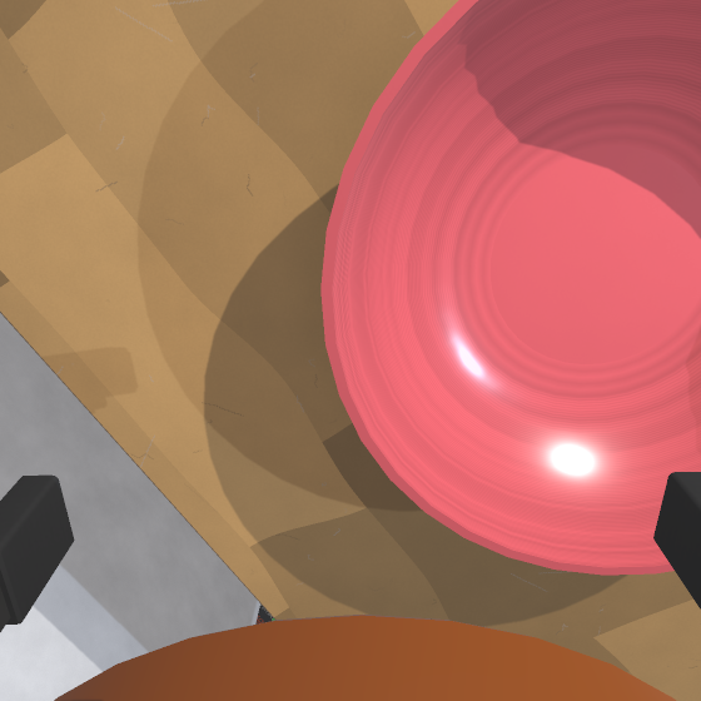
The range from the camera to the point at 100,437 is 28.1 inches.
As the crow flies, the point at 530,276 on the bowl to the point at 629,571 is 3.9 inches.
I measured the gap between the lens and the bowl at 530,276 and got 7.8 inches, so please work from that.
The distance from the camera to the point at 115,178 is 7.7 inches.
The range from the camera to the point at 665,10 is 6.1 inches.
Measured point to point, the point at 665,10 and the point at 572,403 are 4.9 inches apart.
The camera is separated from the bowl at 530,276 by 7.8 inches.
